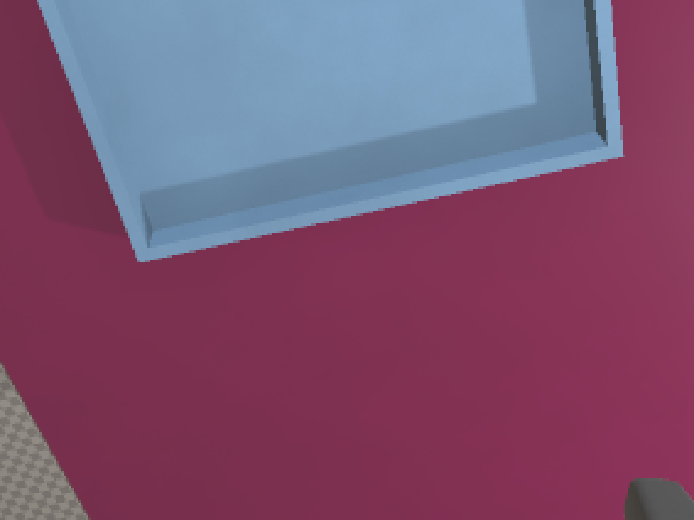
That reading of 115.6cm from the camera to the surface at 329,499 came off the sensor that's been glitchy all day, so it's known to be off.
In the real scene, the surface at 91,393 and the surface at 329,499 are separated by 15cm, point to point.
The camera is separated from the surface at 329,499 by 52.2cm.
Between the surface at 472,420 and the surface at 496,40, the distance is 21.5cm.
